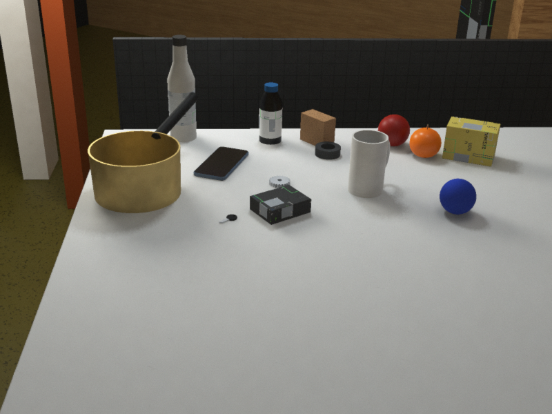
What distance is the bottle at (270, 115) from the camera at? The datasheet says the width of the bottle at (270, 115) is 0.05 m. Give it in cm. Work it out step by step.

Real size = 5.0 cm (your figure)
Edges: (259, 113), (281, 113)
Size in the image = 281 - 259 = 22 px
Focal length ≈ 700 px
Depth = focal length × real size / size in the image = 700 × 5.0 / 22 = 159.1 cm
